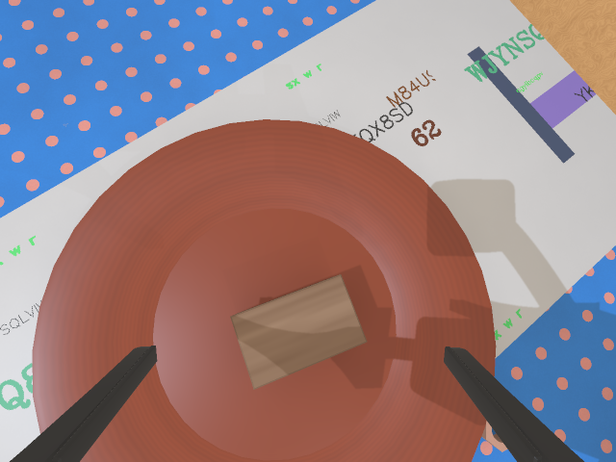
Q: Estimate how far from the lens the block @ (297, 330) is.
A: Roughly 12.8 cm.
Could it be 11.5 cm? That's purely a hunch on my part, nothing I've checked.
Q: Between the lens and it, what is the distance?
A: Roughly 12.8 cm.
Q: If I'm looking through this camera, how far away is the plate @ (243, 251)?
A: Roughly 16 cm.
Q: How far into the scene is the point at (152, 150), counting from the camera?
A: Roughly 17 cm.
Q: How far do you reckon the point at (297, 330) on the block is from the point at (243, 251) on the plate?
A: Roughly 5.2 cm.
